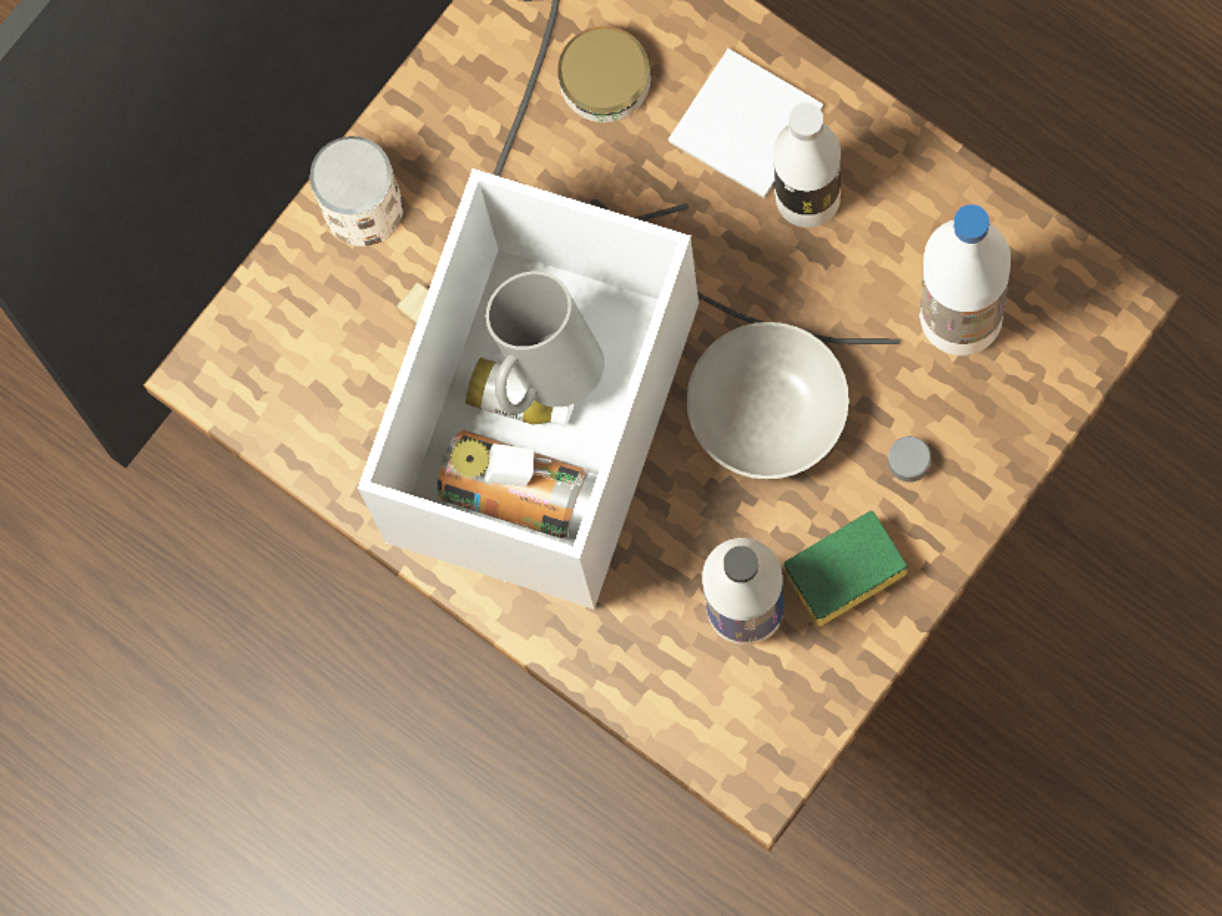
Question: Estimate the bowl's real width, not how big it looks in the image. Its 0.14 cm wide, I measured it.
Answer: About 0.14 m, going by the photo. Is 0.14 cm a typo?

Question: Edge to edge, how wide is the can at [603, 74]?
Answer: 0.08 m.

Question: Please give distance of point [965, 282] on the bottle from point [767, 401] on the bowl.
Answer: 0.27 m.

